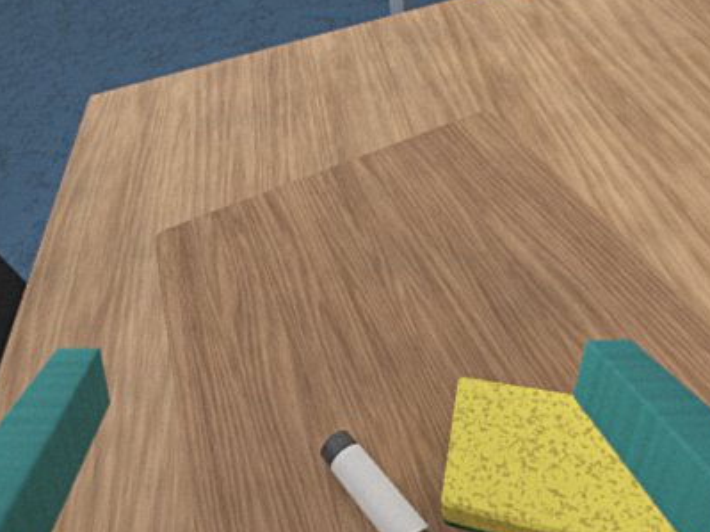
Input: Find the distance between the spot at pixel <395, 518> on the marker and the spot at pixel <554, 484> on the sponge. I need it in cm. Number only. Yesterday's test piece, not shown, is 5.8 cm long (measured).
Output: 6.6
